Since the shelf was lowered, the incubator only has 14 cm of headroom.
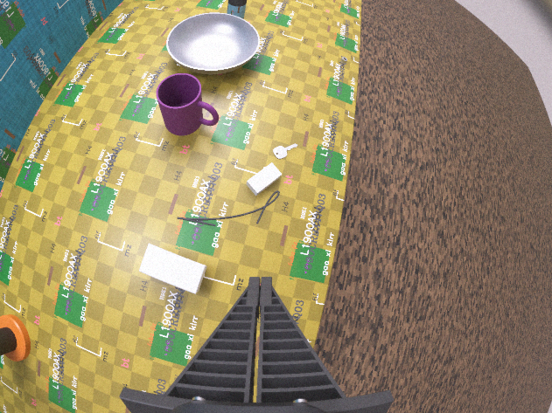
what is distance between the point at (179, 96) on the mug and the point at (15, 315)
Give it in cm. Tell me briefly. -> About 52.8 cm, straight-line.
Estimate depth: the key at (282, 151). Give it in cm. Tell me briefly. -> About 46.5 cm.
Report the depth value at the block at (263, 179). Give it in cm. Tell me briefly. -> About 43.1 cm.
